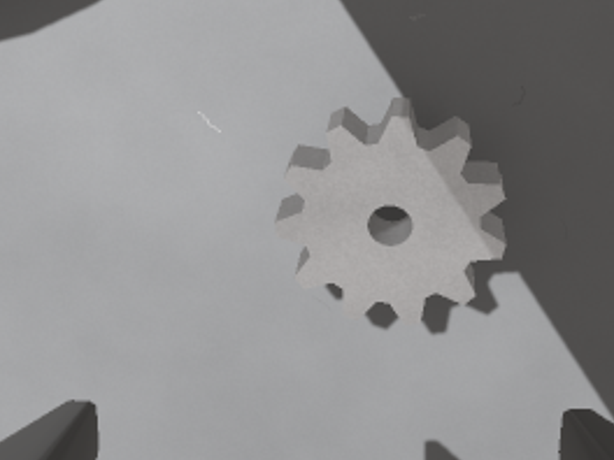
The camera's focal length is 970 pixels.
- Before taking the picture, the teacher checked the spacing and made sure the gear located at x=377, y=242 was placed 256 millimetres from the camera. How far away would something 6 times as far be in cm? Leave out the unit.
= 153.6
